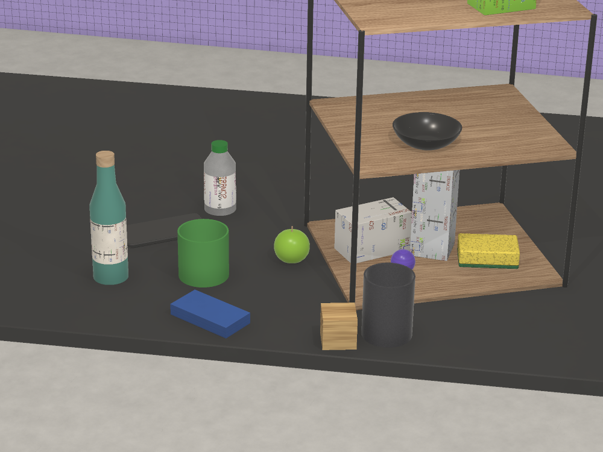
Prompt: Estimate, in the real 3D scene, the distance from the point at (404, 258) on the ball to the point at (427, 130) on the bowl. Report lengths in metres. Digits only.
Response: 0.22

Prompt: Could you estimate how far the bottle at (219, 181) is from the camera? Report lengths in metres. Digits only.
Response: 2.83

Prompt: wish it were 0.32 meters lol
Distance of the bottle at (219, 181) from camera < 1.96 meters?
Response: No

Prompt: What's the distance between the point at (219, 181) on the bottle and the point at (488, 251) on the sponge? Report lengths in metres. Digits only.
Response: 0.52

